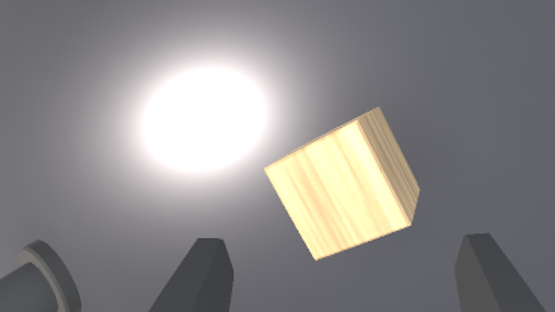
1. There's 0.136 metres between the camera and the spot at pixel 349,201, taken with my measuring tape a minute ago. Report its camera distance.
I'll go with the given 0.136 metres.
